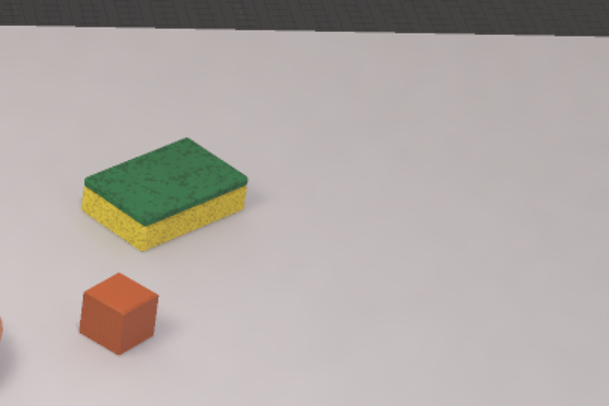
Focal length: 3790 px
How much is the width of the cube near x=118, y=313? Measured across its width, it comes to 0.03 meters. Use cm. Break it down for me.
Real size ≈ 3.0 cm (from the question)
No estimate is needed, so the answer is 3.0 cm.
